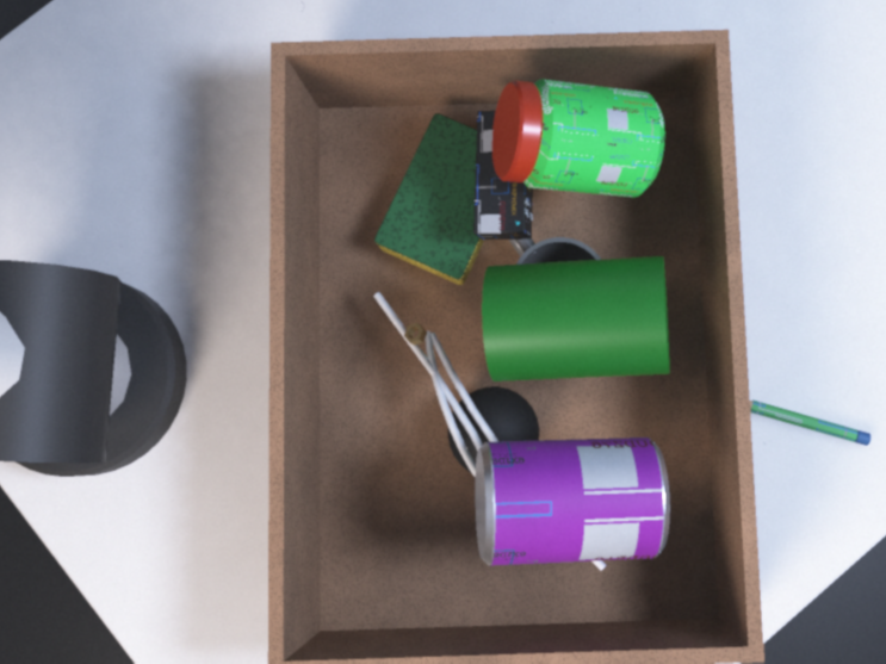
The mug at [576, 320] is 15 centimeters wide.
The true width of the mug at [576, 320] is 15 centimeters.
